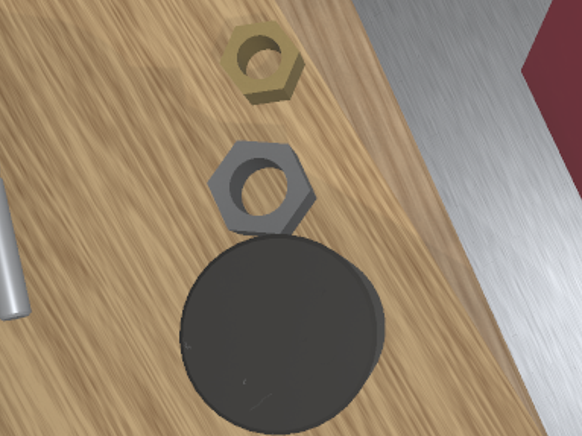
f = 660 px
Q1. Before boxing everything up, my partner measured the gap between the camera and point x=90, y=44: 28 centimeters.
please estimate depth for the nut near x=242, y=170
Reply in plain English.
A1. 25.1 centimeters.

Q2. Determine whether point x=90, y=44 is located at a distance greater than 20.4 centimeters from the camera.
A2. yes

